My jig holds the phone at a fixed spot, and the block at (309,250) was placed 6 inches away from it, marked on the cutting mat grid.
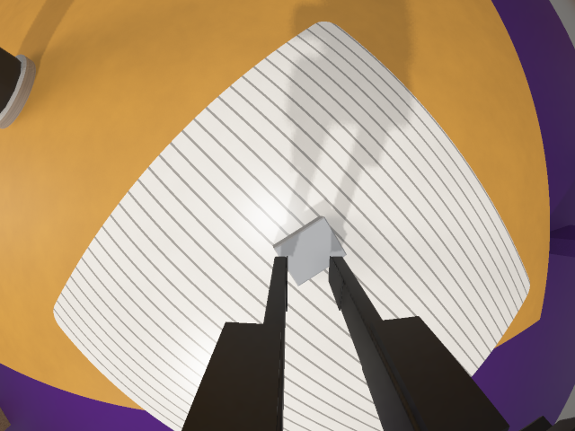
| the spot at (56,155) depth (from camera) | 5.9 inches |
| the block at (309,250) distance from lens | 6 inches |
